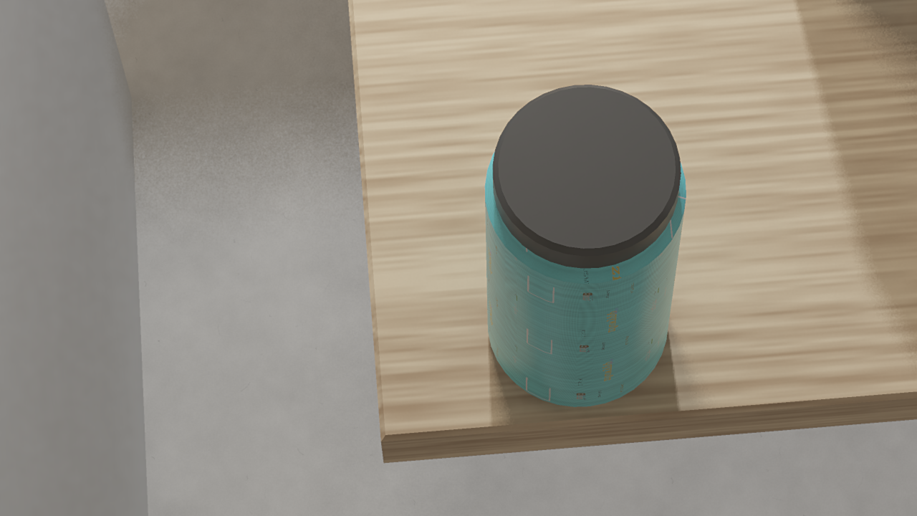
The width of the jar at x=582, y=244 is 0.069 meters.
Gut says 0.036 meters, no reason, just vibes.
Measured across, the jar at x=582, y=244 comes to 0.069 meters.
